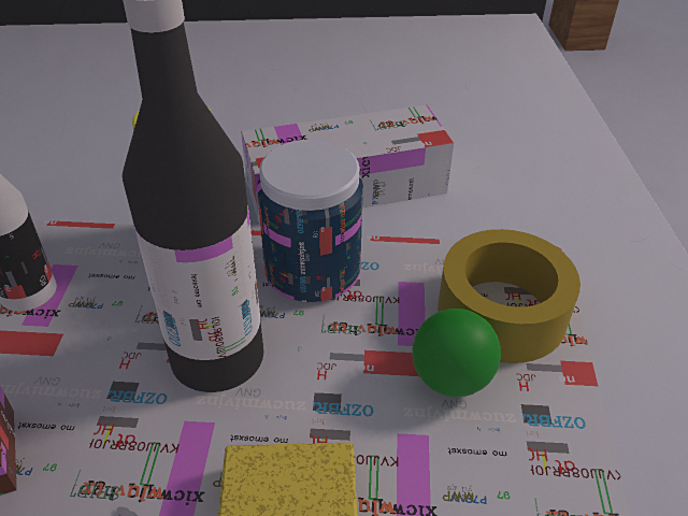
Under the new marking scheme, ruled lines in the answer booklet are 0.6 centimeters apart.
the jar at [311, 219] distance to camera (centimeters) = 54.4
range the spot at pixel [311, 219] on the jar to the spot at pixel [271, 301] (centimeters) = 10.6
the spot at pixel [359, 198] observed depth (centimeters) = 56.5
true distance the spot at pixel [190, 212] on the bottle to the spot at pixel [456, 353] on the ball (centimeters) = 21.2
